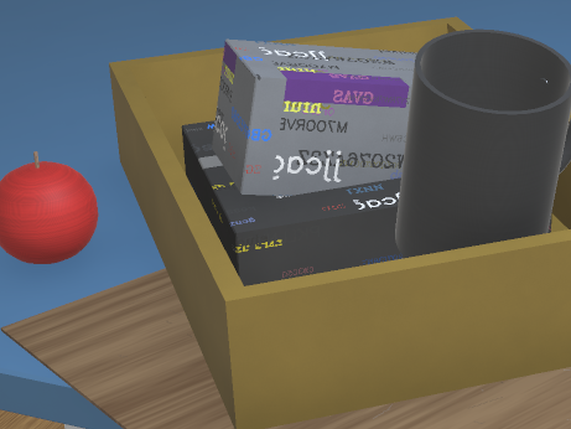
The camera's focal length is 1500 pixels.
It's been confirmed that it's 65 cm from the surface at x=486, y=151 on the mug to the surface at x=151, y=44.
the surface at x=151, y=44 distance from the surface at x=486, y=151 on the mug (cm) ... 65
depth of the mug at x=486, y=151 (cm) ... 74
